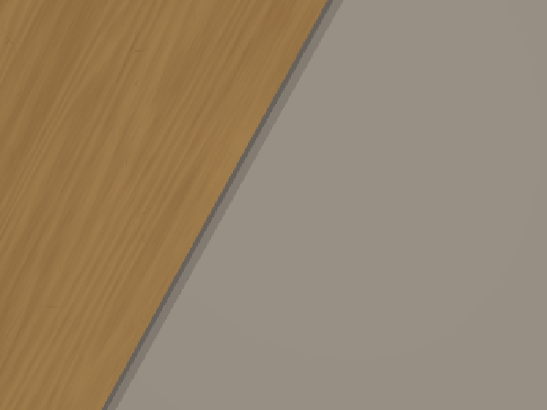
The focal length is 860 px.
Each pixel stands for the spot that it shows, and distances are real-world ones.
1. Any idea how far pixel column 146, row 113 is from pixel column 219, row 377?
about 64.5 cm
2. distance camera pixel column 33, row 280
about 88.4 cm
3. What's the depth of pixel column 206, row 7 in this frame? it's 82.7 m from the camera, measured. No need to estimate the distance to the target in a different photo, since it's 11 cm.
Roughly 82.7 cm. The 82.7 m figure must have the wrong number or unit.
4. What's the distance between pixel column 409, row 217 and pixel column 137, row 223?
about 67.6 cm
